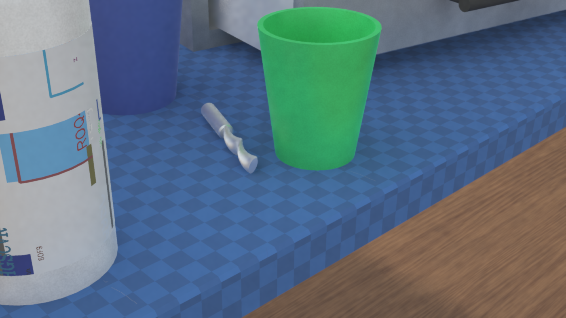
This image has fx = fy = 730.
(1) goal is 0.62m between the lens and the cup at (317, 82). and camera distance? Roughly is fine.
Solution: 0.37m
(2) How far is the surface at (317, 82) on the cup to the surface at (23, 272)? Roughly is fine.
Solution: 0.17m
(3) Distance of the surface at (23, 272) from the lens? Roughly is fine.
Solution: 0.29m
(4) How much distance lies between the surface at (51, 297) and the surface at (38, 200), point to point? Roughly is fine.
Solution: 0.05m
